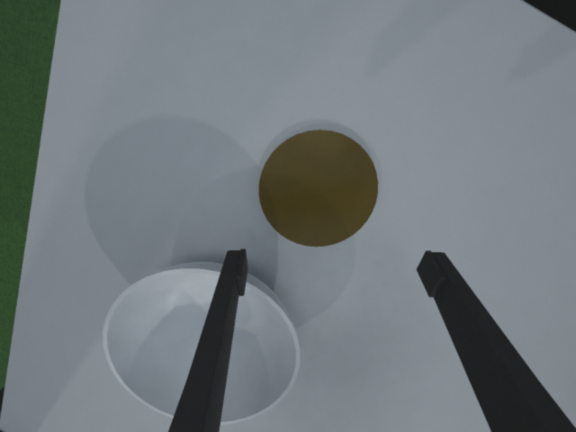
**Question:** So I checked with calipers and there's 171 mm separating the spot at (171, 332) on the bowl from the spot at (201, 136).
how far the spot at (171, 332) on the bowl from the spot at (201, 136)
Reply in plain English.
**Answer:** Going straight from the spot at (171, 332) on the bowl to the spot at (201, 136) covers 171 mm.

